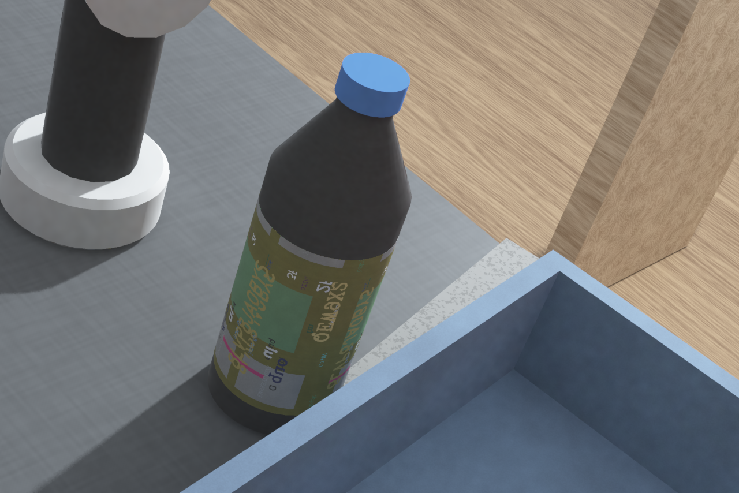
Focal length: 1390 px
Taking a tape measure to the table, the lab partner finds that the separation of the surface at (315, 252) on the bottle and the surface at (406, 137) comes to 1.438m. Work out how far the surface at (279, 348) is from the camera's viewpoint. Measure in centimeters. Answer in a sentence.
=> That's 53.1 centimetres.
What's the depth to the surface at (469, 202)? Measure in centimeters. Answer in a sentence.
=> It's 184.7 centimetres away.
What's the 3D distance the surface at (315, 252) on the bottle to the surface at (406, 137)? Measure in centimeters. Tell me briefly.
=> 143.8 centimetres
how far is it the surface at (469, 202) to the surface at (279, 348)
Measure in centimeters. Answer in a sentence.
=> It comes to 133 centimetres.
